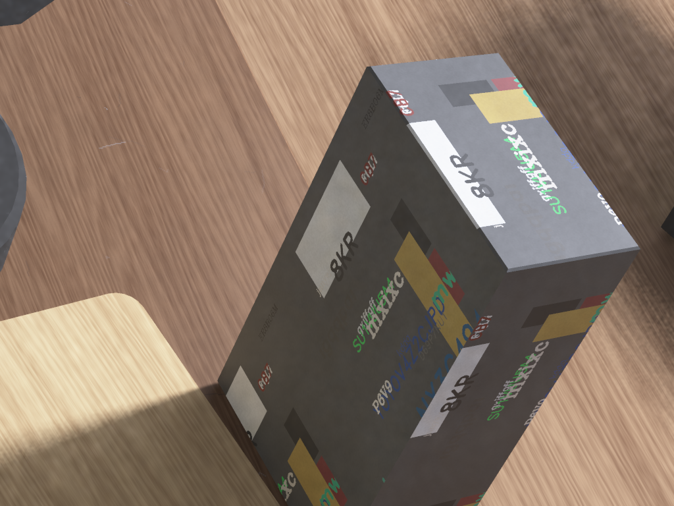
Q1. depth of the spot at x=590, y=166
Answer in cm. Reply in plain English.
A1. Looks like 247.1 centimeters.

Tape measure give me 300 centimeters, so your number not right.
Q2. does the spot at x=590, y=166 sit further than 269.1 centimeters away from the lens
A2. Yep.

